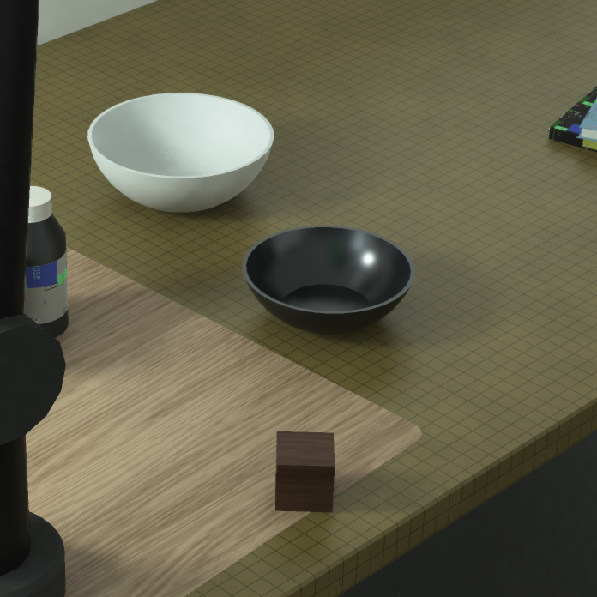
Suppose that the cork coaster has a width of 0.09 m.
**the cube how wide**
0.04 m

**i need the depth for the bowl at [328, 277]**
1.55 m

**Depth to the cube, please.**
1.3 m

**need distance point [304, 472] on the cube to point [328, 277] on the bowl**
0.28 m

